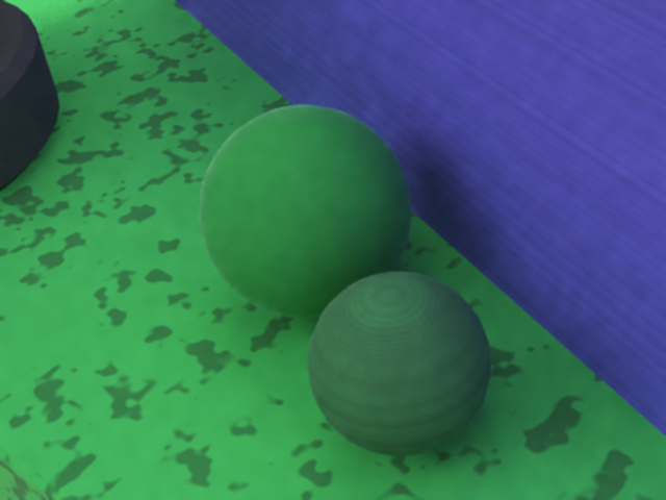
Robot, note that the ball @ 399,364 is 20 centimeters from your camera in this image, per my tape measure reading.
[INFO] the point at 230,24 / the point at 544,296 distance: 15 centimeters
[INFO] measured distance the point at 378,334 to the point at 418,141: 7 centimeters
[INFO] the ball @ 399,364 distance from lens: 20 centimeters
